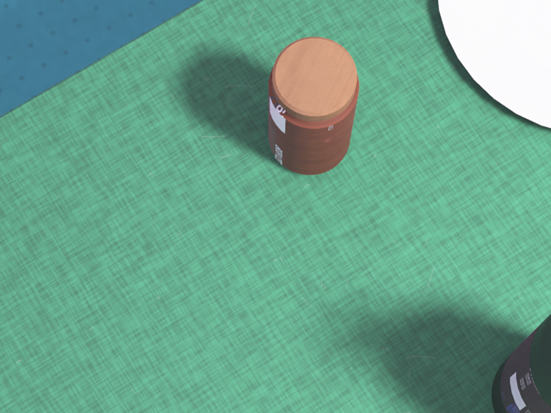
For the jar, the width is 0.059m.
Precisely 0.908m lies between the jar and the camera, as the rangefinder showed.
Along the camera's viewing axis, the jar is 0.908m out.
